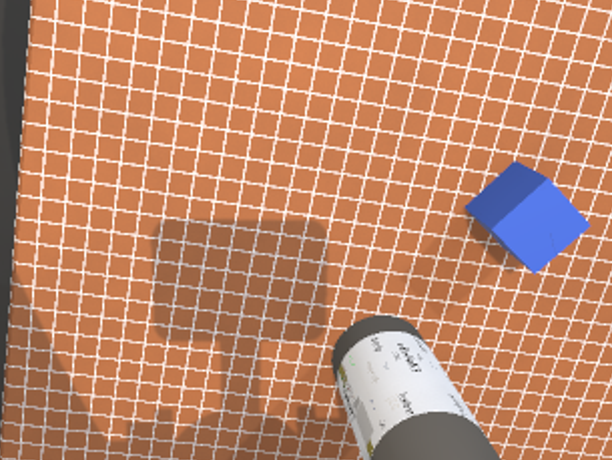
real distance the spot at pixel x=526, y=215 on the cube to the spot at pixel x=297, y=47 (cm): 11
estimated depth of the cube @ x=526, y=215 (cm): 26
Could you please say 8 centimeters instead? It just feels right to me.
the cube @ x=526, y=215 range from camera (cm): 26
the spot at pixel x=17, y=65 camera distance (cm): 79
